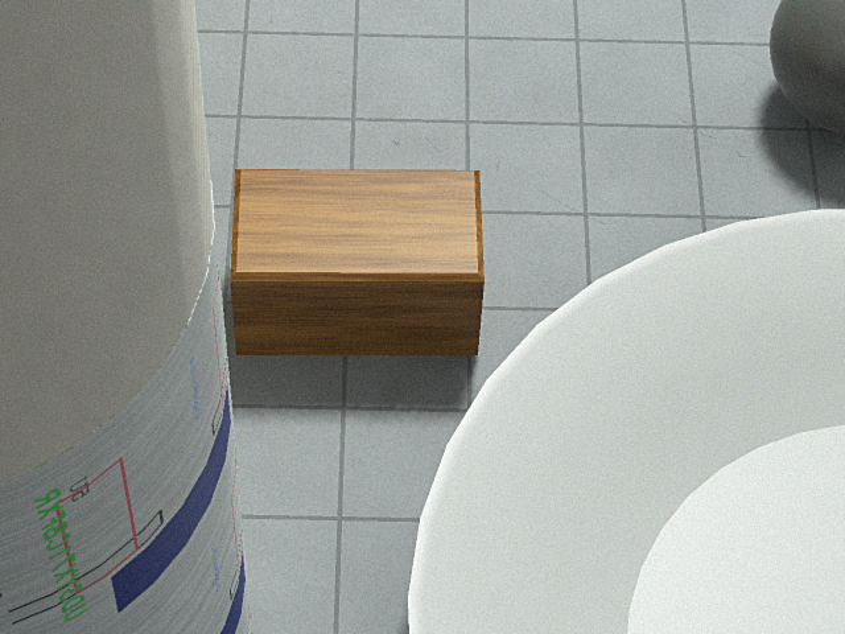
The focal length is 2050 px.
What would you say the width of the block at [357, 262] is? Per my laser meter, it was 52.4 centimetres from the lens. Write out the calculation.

Distance ≈ 52.4 cm (your figure)
Opposite edges: (231, 262), (482, 262)
Span in the image = 482 - 231 = 251 px
Physical span = distance · span in the image / focal length = 52.4 · 251 / 2050 = 6.4 cm
